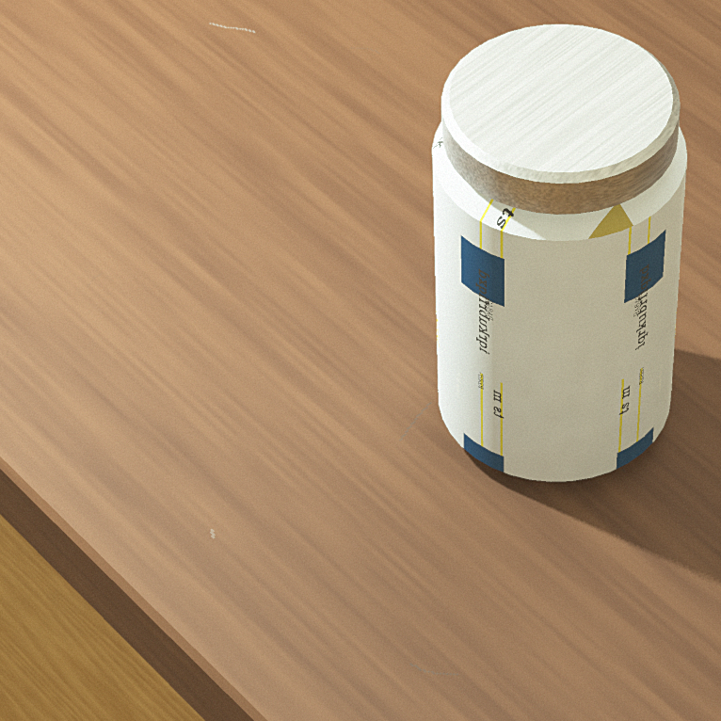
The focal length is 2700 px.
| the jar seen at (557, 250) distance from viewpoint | 70.8 centimetres. |
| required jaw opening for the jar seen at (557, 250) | 6.7 centimetres. |
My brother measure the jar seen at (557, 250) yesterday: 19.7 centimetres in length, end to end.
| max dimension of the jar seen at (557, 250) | 19.7 centimetres. |
